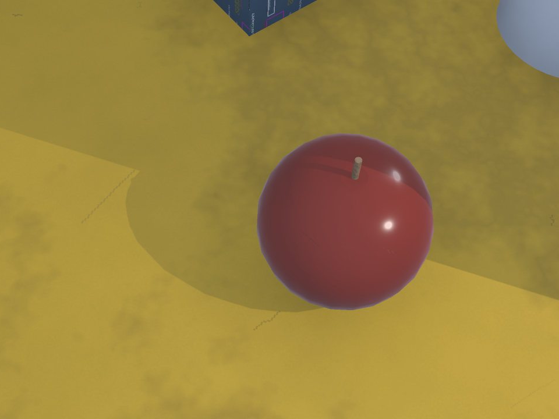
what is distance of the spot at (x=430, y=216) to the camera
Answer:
27.9 cm
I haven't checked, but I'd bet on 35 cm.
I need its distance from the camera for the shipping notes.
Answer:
27.9 cm
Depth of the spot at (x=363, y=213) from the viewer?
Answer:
26.2 cm
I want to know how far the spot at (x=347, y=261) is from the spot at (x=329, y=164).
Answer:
3.5 cm
